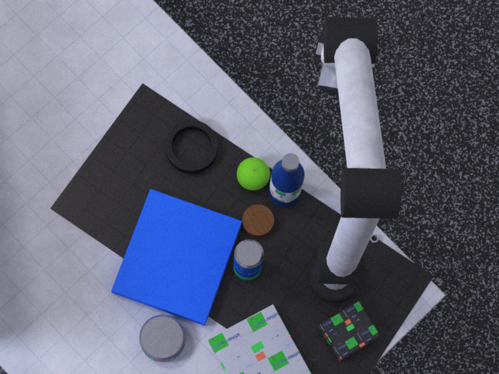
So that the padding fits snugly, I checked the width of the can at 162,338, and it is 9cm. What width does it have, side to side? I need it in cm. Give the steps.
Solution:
Physical size ≈ 9.0 cm (as stated)
No estimate is needed, so the answer is 9.0 cm.
